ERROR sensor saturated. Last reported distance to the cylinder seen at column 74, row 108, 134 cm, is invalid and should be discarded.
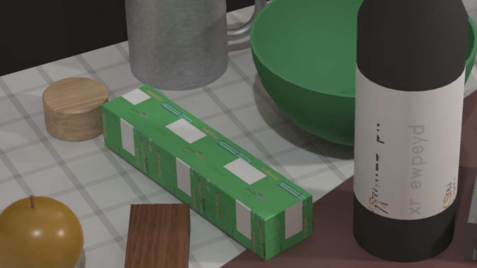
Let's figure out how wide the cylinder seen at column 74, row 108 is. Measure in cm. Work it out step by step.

Distance ≈ 129.5 cm
Opposite edges: (43, 109), (101, 109)
Size in the image = 101 - 43 = 58 px
Focal length ≈ 1610 px
True size = distance · size in the image / focal length = 129.5 · 58 / 1610 = 4.7 cm
